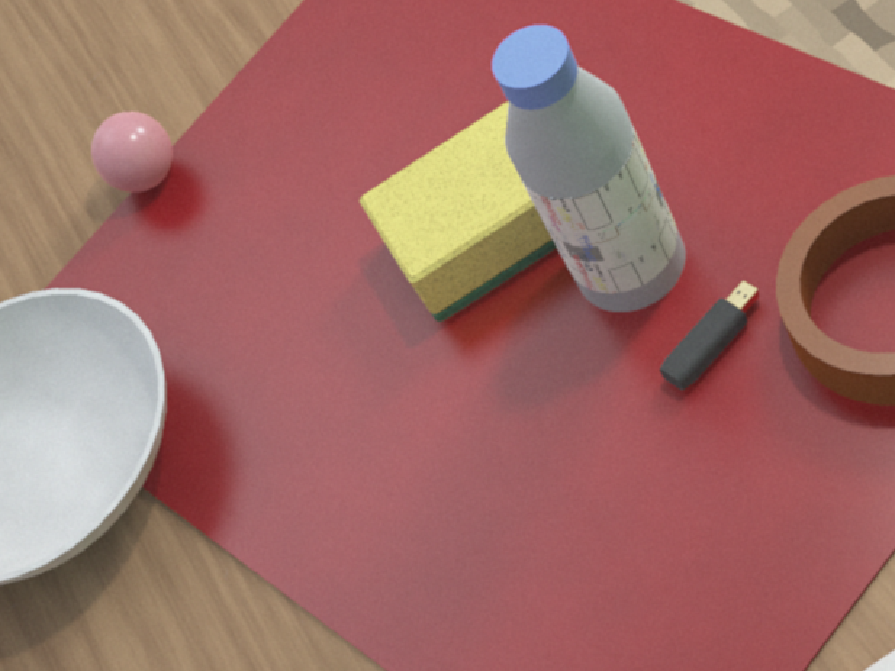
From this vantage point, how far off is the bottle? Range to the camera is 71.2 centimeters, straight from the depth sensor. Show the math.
Distance = 71.2 cm (as stated)
Answer: 71.2 cm
